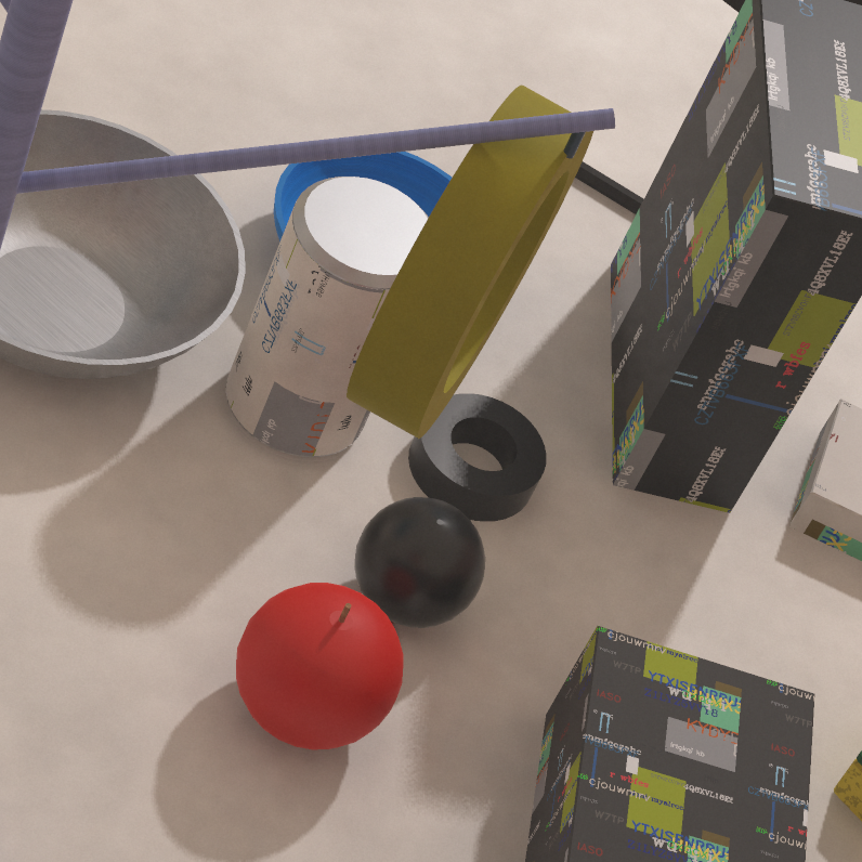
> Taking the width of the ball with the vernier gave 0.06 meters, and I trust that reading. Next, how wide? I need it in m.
0.06 meters.
